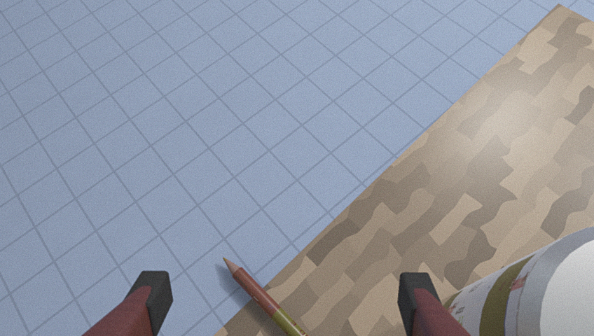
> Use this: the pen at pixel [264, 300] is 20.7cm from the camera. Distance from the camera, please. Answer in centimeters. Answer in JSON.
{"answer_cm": 20.7}
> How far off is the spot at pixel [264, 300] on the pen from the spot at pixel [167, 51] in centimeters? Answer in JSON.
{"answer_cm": 19.7}
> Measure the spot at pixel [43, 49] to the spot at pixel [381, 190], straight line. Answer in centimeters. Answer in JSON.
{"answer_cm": 27.6}
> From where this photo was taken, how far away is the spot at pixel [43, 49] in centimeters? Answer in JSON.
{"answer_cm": 30.7}
